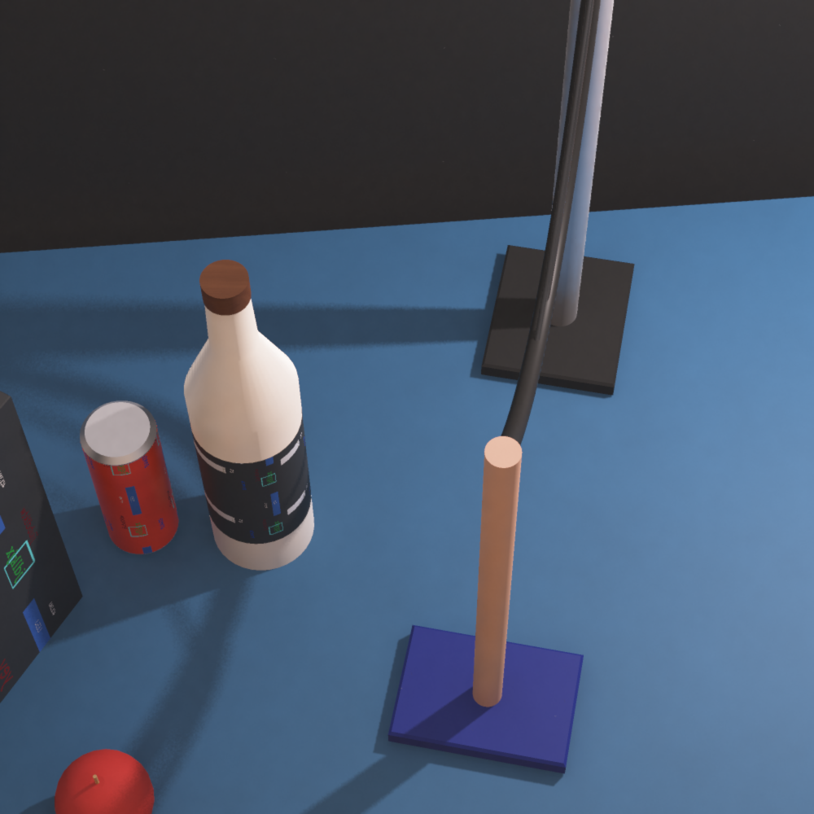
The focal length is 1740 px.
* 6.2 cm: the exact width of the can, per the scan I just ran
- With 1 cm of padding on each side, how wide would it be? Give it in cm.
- 8.2 cm
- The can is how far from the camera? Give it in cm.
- roughly 142.8 cm
